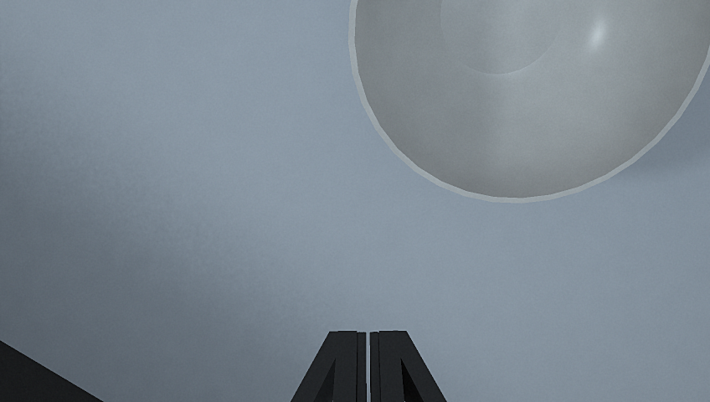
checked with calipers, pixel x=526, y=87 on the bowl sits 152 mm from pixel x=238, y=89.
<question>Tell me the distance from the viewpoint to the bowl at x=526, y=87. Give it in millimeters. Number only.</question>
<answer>335</answer>
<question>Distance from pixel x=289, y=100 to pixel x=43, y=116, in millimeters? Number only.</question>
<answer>134</answer>
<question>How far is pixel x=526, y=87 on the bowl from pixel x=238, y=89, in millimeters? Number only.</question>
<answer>152</answer>
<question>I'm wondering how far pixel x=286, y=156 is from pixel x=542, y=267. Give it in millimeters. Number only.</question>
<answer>168</answer>
